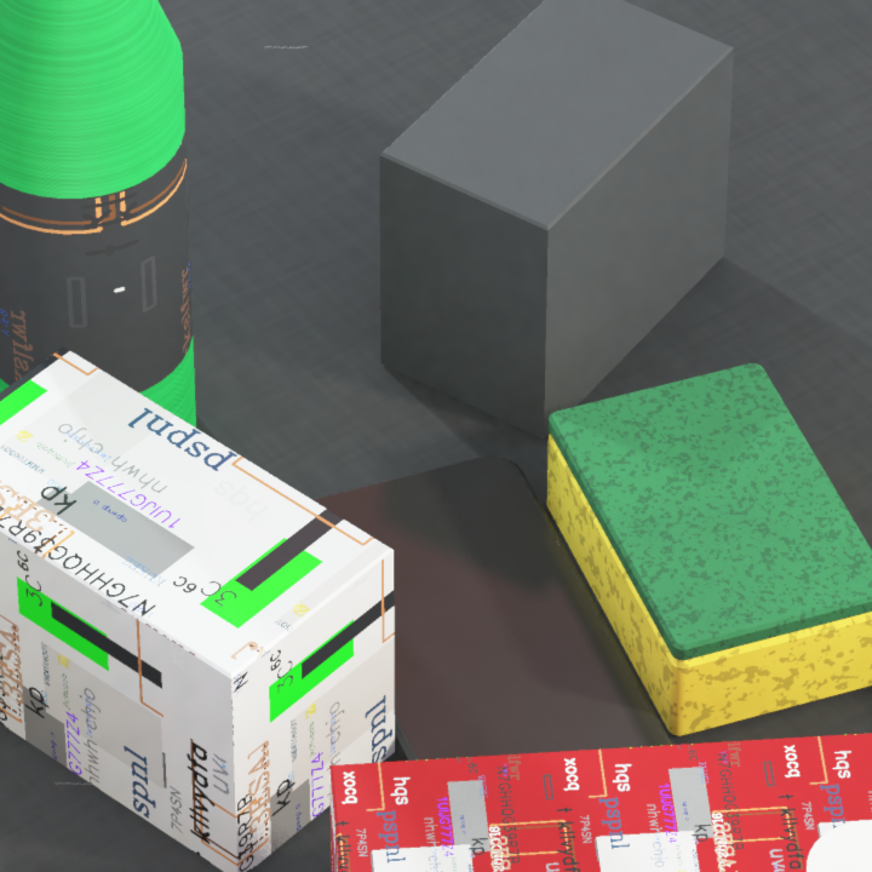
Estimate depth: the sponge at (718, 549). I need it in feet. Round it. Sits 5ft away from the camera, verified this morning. 5ft.
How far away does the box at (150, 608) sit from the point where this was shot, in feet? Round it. 5ft.
